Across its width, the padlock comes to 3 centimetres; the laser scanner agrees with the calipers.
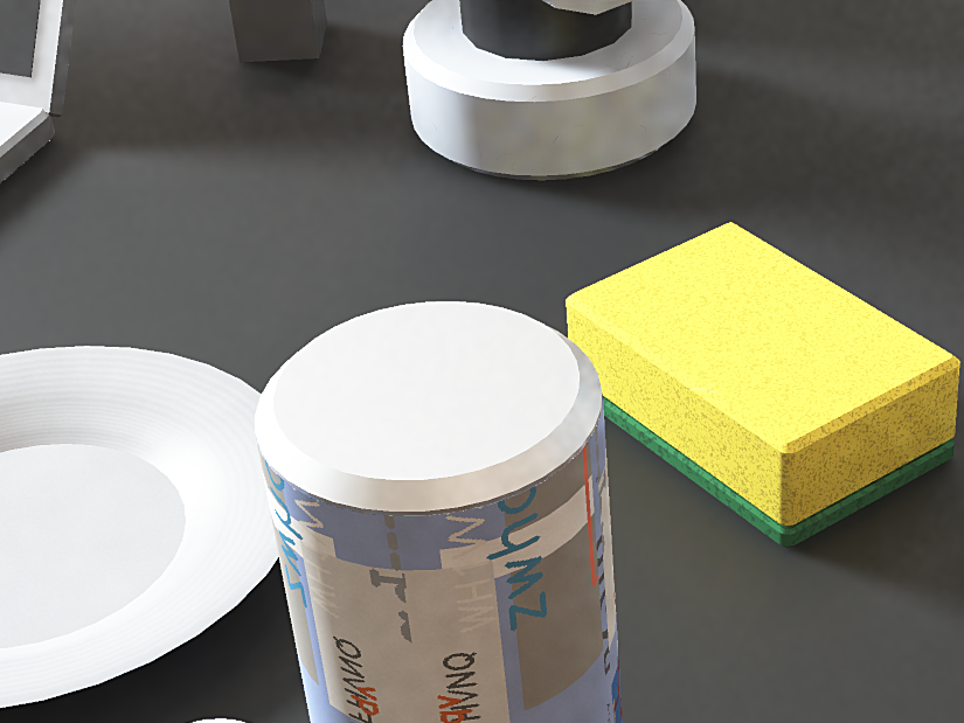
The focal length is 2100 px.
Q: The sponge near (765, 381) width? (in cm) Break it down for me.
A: Distance from the camera ≈ 56.9 cm
Edges: (687, 475), (830, 281)
Size in pixels = √((830 - 687)² + (475 - 281)²) = 241 px
Real size = distance from the camera · size in pixels / focal length = 56.9 · 241 / 2100 = 6.5 cm
